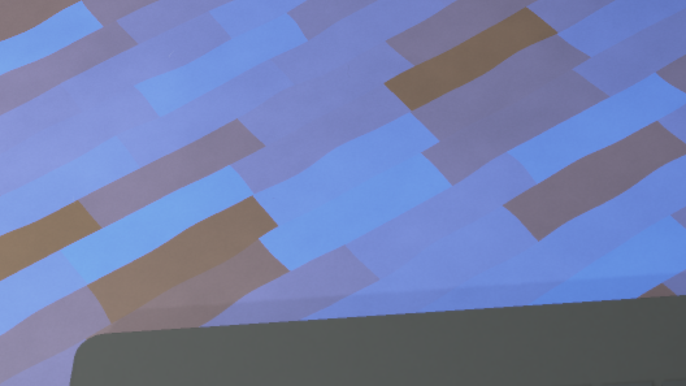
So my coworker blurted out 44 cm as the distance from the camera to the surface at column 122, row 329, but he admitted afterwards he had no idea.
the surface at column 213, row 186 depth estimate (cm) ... 62
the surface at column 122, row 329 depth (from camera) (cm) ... 58
